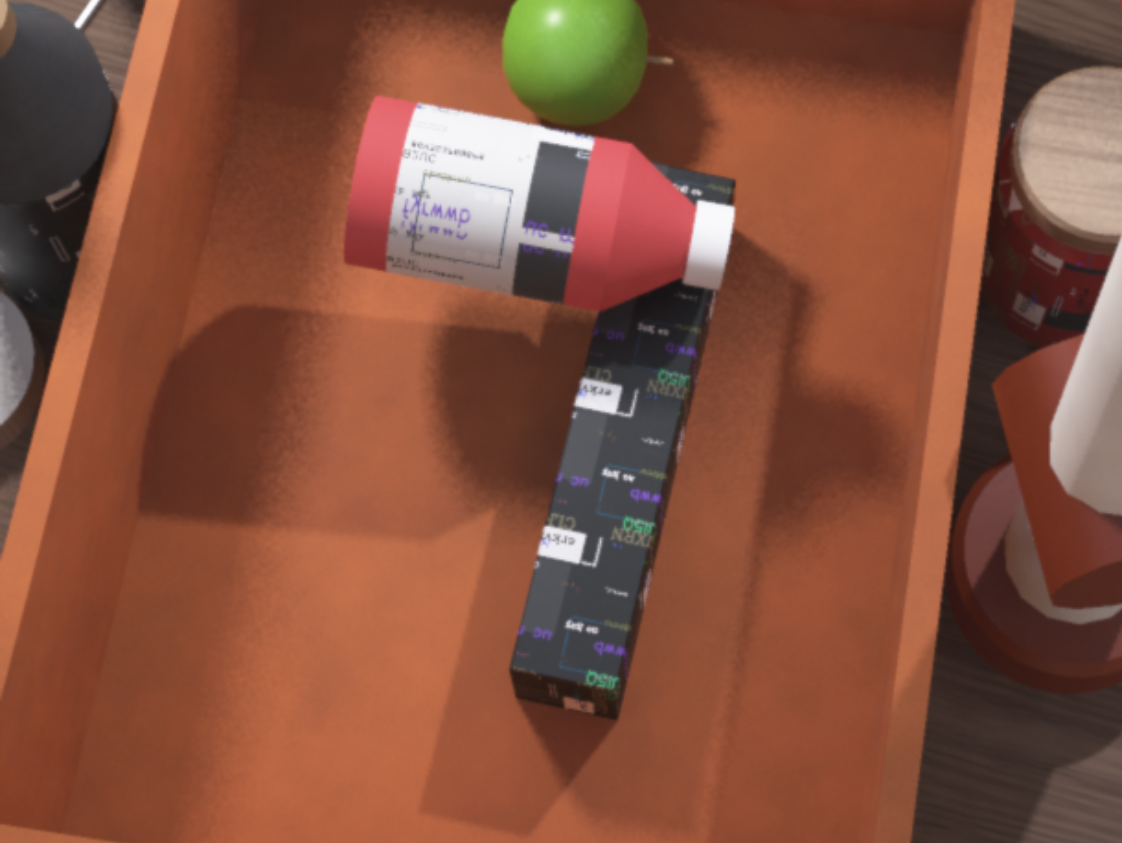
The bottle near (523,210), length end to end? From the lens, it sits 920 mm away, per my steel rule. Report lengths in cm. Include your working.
Distance ≈ 92.0 cm (given)
Endpoints: (353, 178), (727, 248)
Apparent size = √((727 − 353)² + (248 − 178)²) = 380 px
Focal length ≈ 2660 px
Actual size = distance × apparent size / focal length = 92.0 × 380 / 2660 = 13.1 cm
